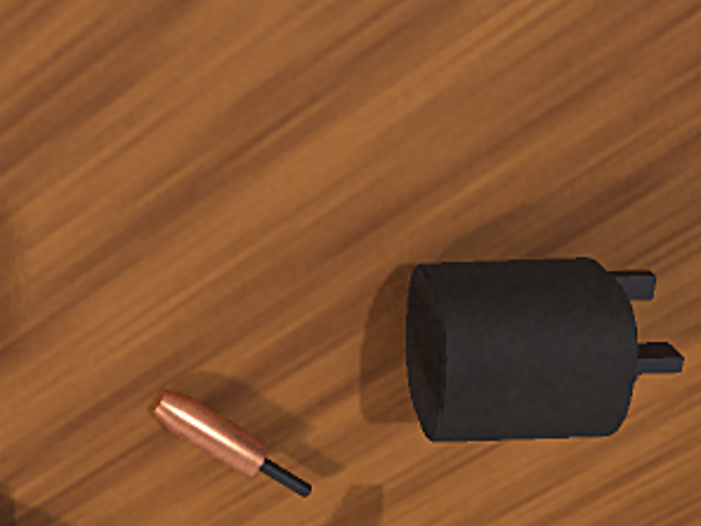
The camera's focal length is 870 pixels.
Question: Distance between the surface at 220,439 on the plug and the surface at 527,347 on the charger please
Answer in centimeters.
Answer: About 8.3 cm.

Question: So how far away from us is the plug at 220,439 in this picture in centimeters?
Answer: About 22.3 cm.

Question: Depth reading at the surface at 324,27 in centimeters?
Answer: About 20.1 cm.

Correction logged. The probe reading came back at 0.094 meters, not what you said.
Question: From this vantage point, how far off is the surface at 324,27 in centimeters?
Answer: 9.4 cm.

